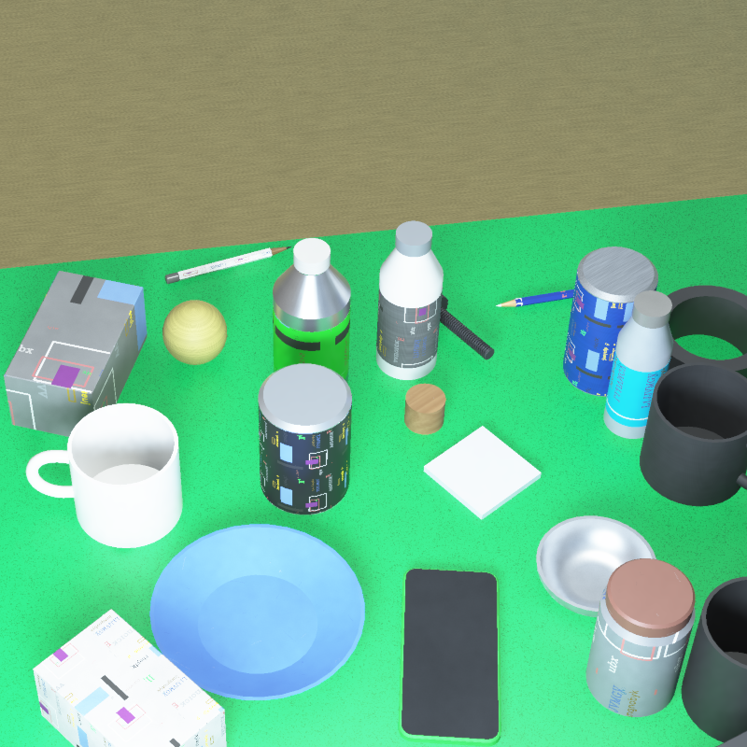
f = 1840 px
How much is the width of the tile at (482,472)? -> 0.07 meters
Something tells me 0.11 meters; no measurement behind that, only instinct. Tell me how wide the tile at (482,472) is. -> 0.07 meters
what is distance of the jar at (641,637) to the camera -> 1.3 meters
